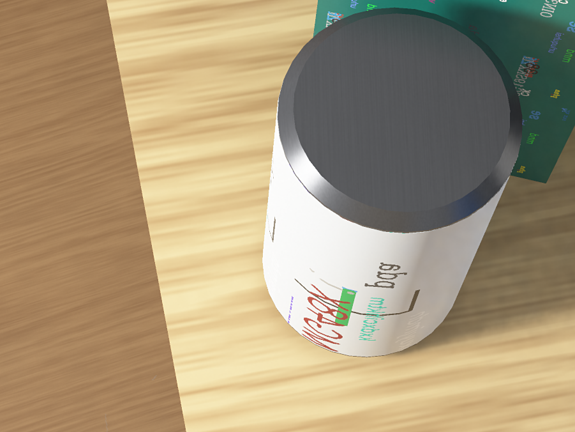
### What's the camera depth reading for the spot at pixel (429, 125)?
around 45cm

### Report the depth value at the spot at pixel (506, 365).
around 55.4cm

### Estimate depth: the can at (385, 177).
around 44.4cm

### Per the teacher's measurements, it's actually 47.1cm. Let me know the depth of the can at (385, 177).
47.1cm

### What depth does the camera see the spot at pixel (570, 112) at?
around 55.8cm

